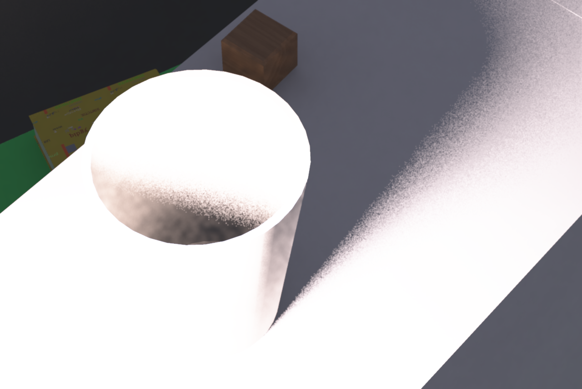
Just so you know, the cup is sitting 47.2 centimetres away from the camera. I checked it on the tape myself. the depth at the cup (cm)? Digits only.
47.2
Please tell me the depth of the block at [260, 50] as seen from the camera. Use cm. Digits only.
51.8
